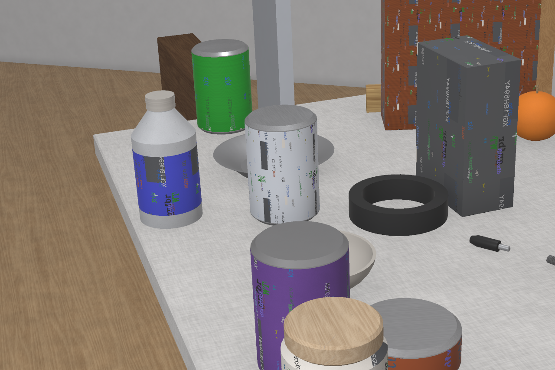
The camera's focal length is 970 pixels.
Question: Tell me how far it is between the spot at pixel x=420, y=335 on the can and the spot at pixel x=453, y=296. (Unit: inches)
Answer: ~5.1 in

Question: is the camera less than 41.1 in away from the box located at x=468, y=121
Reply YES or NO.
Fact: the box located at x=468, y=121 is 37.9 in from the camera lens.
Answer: YES

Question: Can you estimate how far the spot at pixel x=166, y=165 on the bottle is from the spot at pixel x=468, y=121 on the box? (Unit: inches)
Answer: ~12 in

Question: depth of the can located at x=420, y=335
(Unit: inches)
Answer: ~29 in

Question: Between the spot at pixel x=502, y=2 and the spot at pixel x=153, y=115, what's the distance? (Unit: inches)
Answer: ~18.6 in

